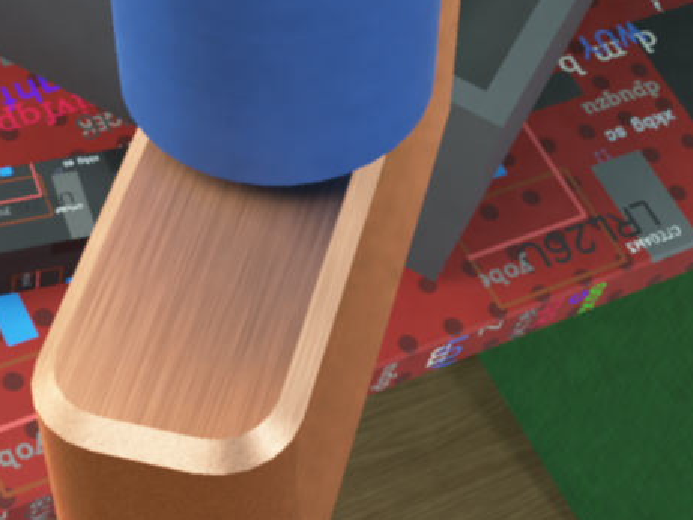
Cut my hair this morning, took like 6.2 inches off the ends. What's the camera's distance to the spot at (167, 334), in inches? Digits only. 9
